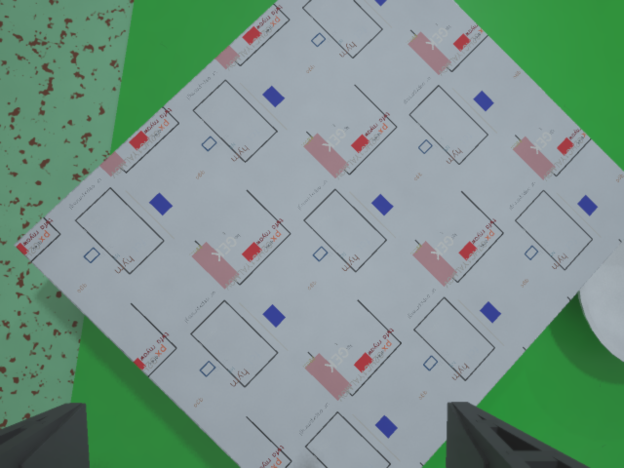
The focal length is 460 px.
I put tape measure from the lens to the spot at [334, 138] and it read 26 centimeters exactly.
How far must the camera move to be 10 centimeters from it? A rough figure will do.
16 centimeters
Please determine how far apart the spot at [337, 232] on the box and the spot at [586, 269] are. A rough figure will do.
15 centimeters
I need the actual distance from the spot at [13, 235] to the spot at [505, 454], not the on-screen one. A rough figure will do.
33 centimeters
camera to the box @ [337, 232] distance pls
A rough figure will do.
26 centimeters
